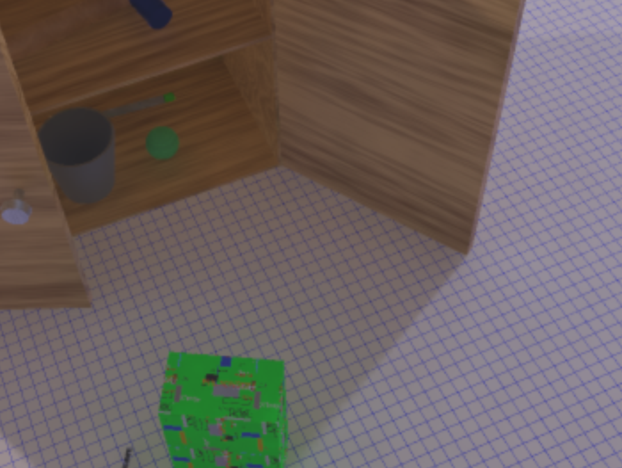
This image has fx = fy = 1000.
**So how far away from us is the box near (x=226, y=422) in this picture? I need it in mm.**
829 mm.

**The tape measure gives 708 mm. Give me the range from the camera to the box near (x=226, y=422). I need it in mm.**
708 mm.

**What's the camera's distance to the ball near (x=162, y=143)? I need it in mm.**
985 mm.

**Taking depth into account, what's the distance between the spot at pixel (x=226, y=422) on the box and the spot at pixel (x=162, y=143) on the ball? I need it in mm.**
365 mm.

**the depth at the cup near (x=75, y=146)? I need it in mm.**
987 mm.

